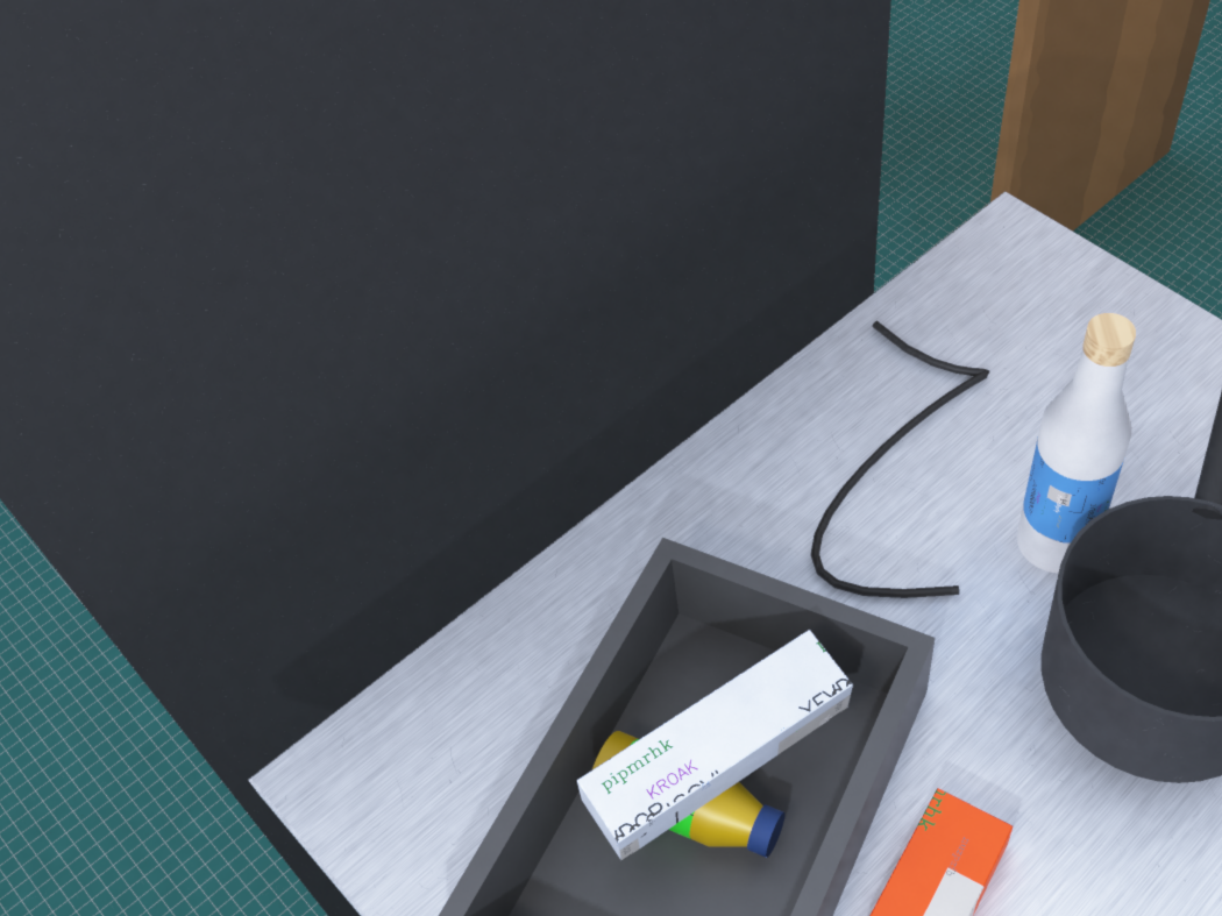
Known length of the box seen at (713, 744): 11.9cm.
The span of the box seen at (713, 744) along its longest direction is 11.9cm.
